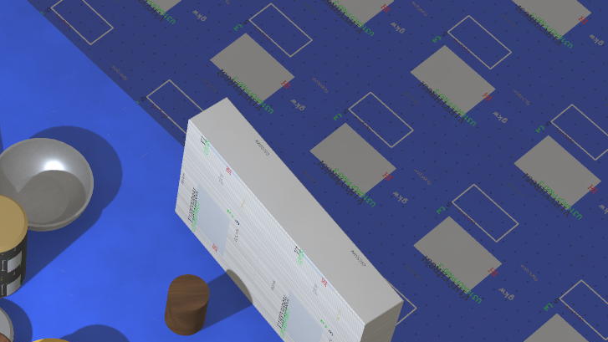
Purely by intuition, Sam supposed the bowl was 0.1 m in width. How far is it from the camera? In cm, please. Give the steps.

Actual size ≈ 11.1 cm
Opposite edges: (8, 147), (78, 215)
Size in pixels = sqrt((78 - 8)^2 + (215 - 147)^2) = 98 px
Focal length ≈ 2520 px
Depth = focal length * actual size / size in pixels = 2520 * 11.1 / 98 = 285.4 cm
